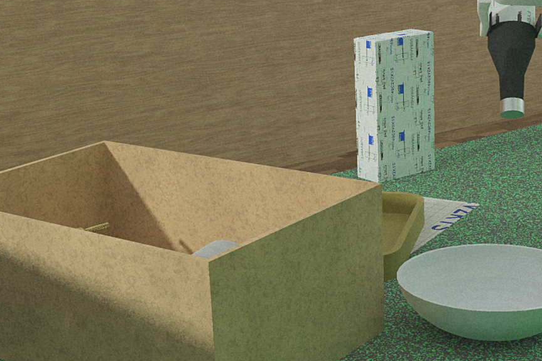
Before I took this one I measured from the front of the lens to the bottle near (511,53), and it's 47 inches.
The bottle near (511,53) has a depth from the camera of 47 inches.
